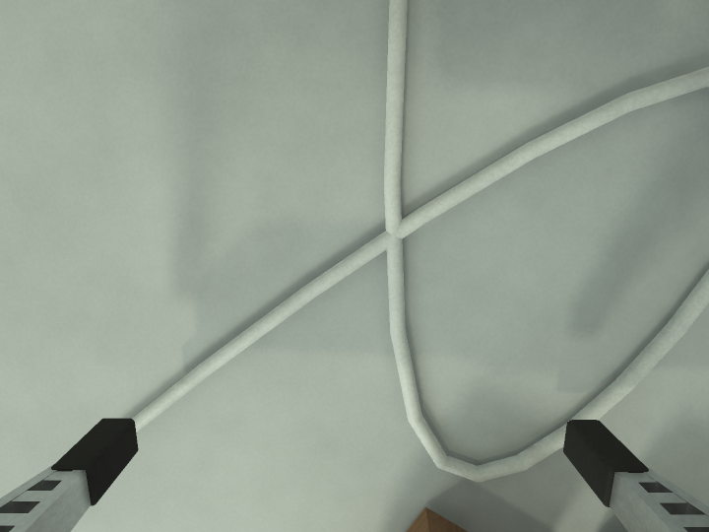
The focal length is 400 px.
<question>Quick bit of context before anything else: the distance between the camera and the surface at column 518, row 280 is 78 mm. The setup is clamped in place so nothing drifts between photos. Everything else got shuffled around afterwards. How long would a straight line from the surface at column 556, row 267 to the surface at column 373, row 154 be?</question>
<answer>around 42 mm</answer>
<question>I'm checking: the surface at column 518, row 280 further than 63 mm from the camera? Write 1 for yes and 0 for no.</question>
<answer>1</answer>
